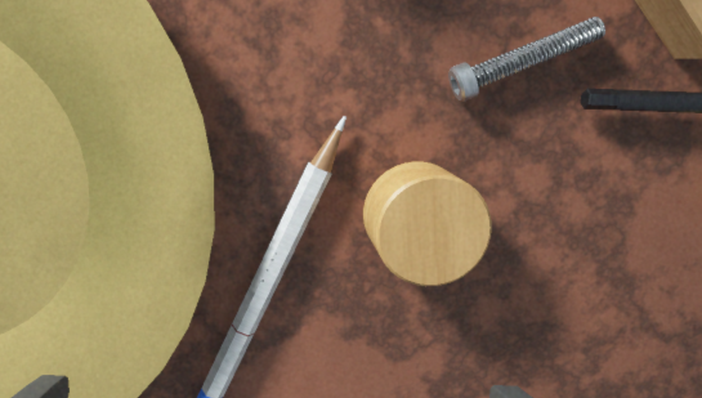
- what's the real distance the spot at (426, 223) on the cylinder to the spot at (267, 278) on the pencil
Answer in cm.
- 6.1 cm
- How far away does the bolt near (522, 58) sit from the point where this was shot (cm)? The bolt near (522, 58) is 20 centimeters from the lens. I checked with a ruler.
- 20 cm
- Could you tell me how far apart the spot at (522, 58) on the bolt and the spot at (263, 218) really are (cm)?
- 10.4 cm
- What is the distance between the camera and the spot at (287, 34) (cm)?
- 19.6 cm
